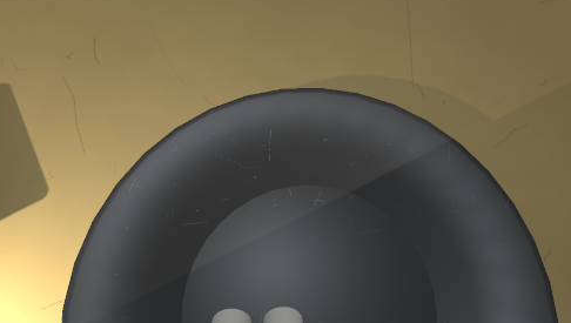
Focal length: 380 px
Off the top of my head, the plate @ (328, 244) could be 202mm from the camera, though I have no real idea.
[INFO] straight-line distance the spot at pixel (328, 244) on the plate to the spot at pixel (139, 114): 116mm
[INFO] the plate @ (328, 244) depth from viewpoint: 181mm
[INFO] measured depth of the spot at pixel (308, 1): 218mm
